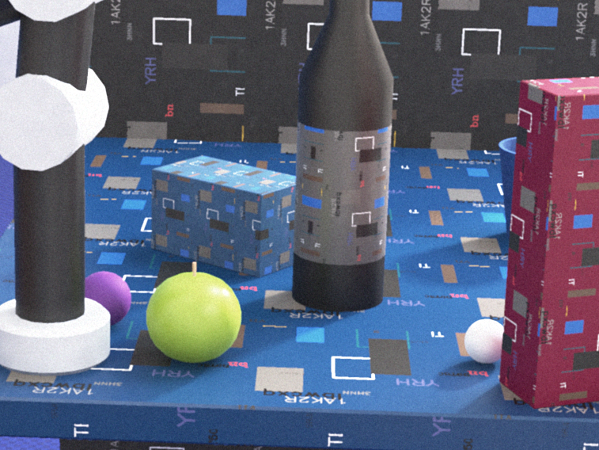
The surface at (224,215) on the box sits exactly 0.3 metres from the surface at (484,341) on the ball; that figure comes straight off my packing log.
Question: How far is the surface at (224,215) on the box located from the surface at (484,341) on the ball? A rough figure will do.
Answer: You said it's 0.3 metres.

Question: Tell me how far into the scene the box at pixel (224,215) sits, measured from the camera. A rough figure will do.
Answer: That's 1.42 metres.

